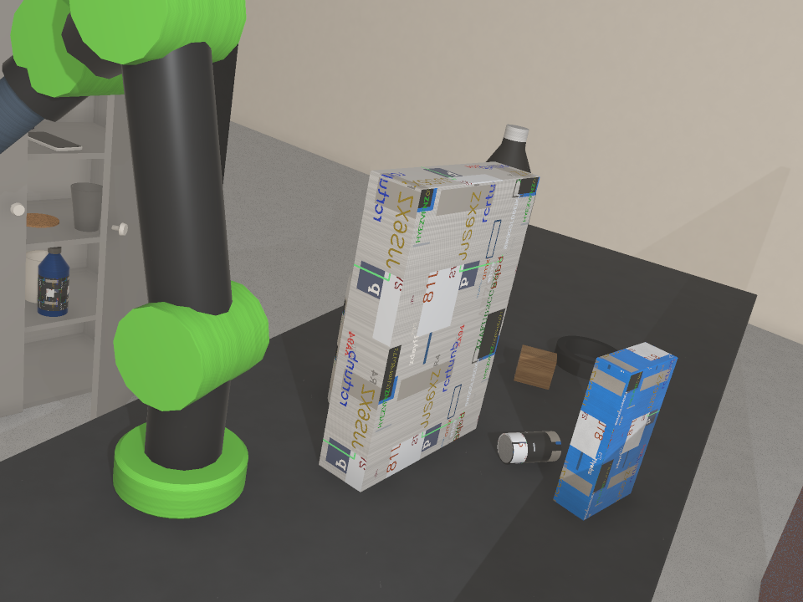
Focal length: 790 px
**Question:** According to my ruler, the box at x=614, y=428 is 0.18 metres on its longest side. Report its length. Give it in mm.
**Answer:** From what you told me, 180 mm.

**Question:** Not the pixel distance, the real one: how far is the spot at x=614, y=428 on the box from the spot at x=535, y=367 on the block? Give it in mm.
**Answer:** I get 293 mm.

